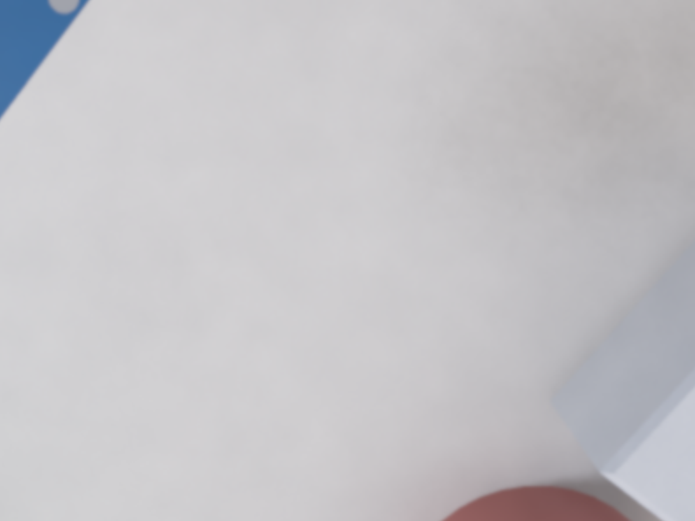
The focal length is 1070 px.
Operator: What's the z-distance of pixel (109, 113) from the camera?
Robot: 0.191 m
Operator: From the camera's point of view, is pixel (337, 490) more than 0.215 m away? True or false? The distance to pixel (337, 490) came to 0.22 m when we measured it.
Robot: true
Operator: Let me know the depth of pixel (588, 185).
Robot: 0.208 m
